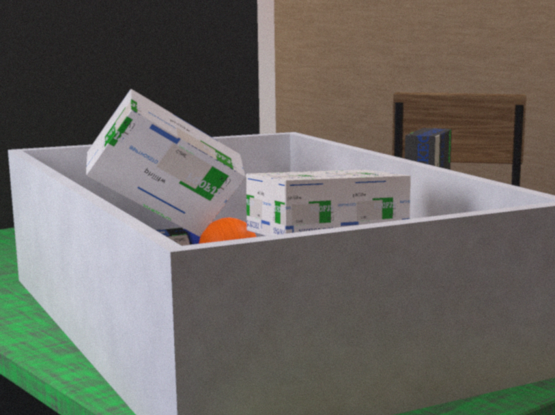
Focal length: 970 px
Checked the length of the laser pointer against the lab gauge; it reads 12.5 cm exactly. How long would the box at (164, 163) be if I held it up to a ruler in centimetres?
About 17.3 cm.
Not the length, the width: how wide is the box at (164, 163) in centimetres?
About 11.7 cm.
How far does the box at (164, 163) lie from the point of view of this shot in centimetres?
About 117.5 cm.
